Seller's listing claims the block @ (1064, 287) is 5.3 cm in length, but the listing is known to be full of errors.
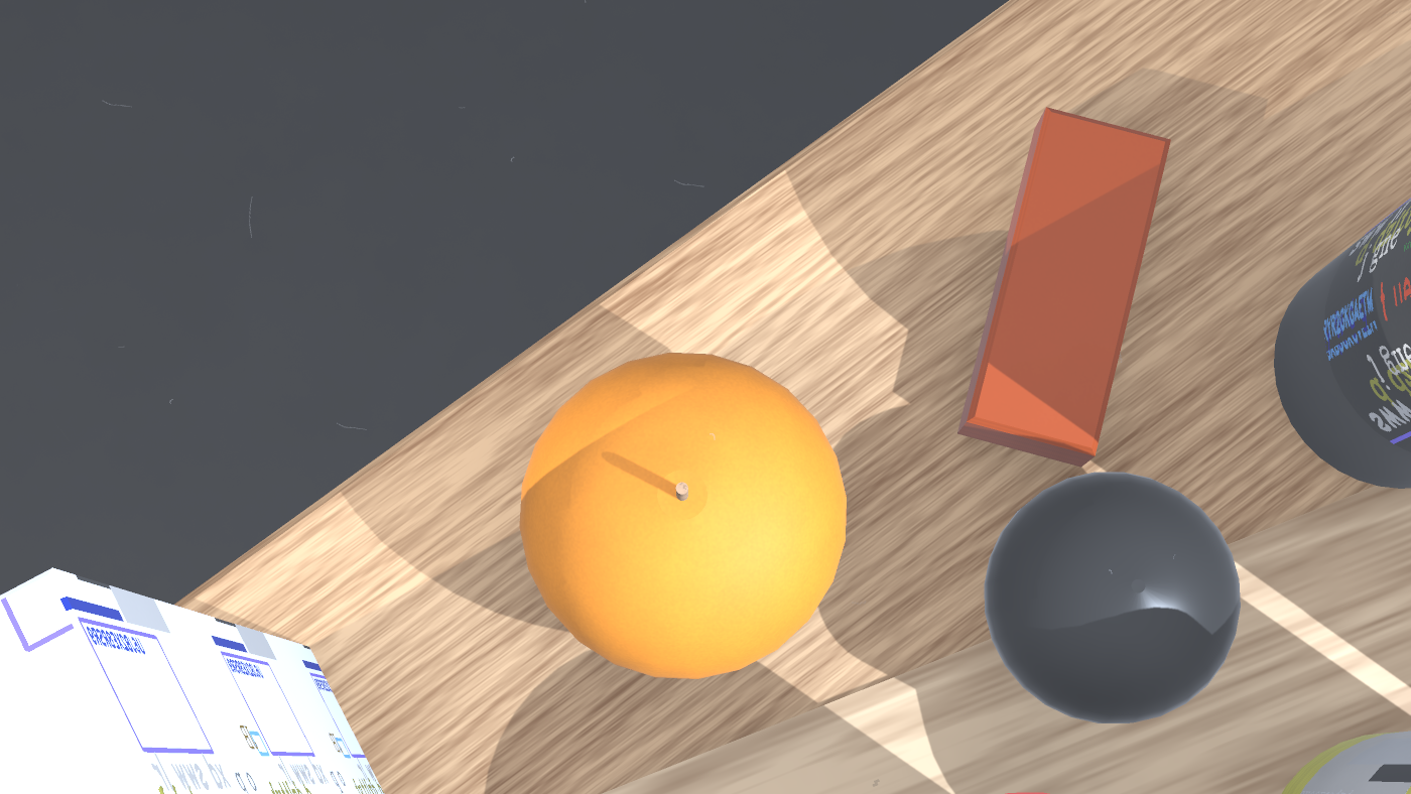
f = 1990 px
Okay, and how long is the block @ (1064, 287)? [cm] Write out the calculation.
Distance from the camera: about 47.6 cm
Endpoints: (1024, 450), (1107, 123)
Apparent size = sqrt((1107 - 1024)^2 + (450 - 123)^2) = 337 px
True size = distance from the camera * apparent size / focal length = 47.6 * 337 / 1990 = 8.1 cm
